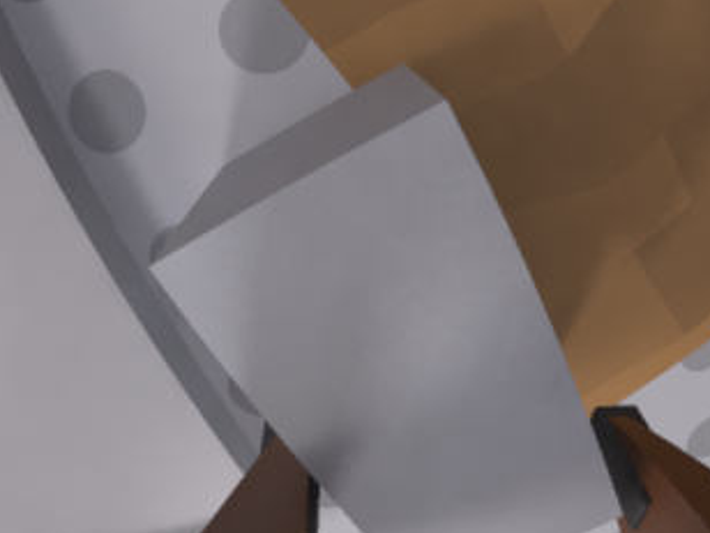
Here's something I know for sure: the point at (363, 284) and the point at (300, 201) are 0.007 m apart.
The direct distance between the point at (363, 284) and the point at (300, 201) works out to 0.007 m.
